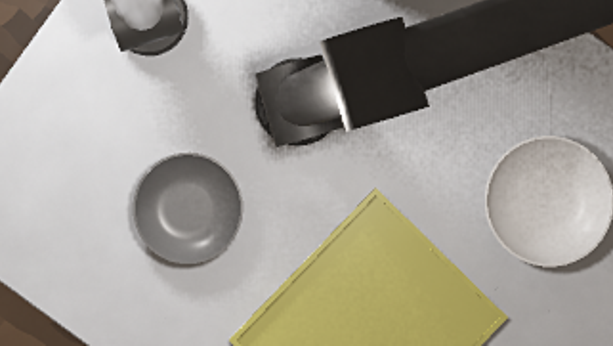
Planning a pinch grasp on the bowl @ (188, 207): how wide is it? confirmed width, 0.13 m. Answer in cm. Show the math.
Physical span = 13.0 cm (given)
So the width is 13.0 cm.
